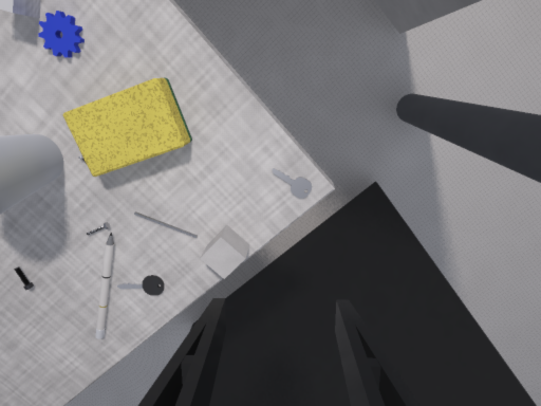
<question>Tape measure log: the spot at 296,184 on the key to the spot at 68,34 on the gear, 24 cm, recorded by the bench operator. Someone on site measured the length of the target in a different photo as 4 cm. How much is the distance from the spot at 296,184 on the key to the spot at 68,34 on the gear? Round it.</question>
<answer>It's 24 cm, as stated.</answer>
